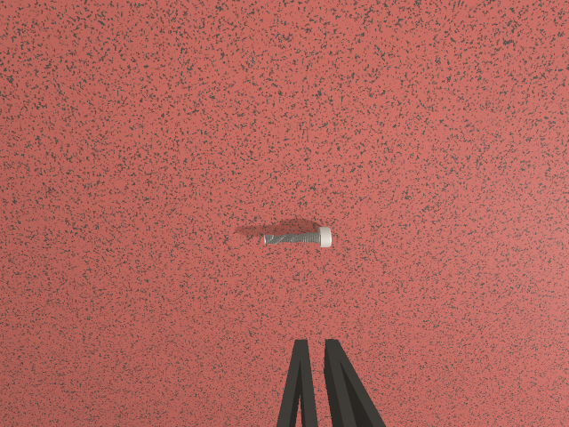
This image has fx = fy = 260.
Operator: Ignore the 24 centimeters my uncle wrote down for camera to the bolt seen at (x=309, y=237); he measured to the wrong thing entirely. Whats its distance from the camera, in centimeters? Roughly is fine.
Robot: Roughly 19 centimeters
